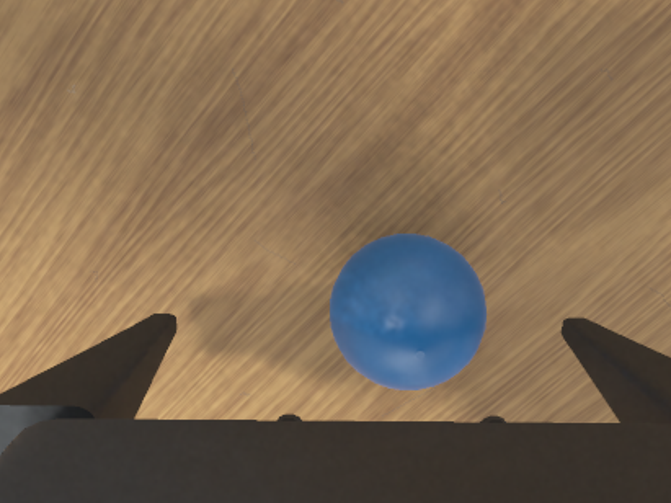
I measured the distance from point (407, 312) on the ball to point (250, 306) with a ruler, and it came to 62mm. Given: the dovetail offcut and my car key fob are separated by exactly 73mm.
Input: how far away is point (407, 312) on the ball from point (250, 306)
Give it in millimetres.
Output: 62mm
